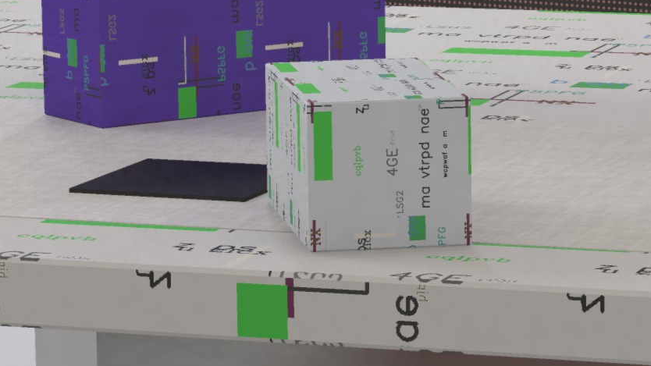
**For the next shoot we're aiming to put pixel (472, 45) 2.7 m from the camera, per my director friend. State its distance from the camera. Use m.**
2.3

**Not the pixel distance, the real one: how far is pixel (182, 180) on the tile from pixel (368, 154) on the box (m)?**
0.19

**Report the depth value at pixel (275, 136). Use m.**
1.76

